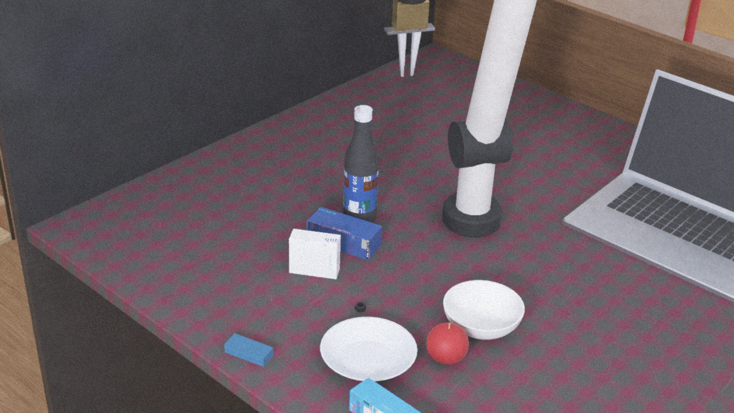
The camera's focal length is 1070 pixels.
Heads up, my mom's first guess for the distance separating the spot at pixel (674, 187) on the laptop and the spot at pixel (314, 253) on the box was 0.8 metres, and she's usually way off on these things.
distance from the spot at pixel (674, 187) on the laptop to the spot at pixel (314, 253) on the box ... 0.7 metres
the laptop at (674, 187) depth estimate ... 2 metres
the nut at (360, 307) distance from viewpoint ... 1.7 metres
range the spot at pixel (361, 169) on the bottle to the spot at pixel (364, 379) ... 0.4 metres
